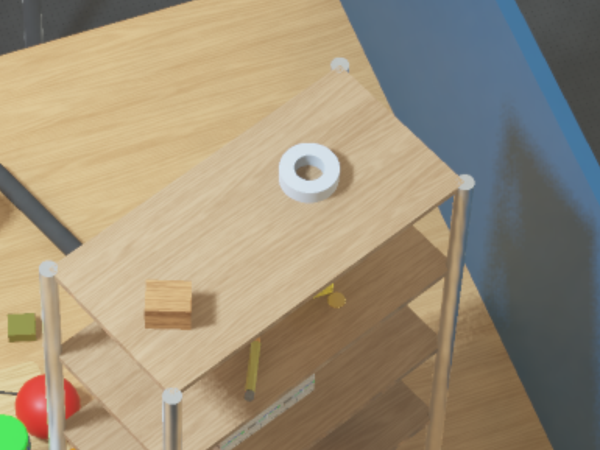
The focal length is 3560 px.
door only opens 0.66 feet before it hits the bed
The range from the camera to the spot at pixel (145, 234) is 12 feet.
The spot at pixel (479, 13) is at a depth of 13 feet.
